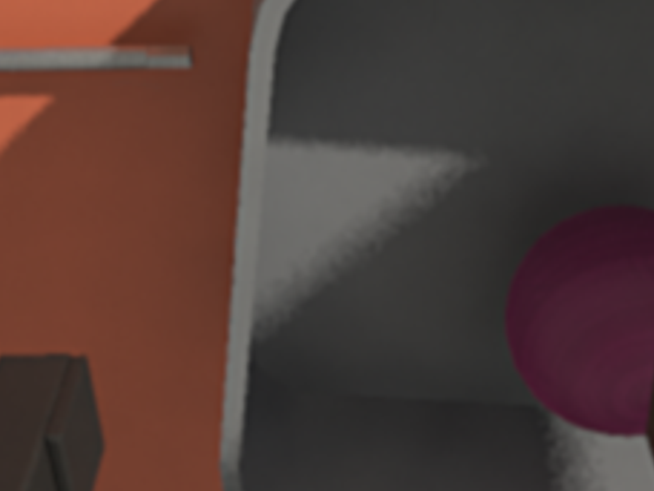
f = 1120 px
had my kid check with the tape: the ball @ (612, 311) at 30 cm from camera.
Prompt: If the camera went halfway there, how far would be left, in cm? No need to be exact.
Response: That comes to 15 cm.

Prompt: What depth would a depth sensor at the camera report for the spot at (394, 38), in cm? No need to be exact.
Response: It's 32 cm away.

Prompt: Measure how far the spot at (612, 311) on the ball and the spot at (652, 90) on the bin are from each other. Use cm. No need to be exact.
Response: 7 cm

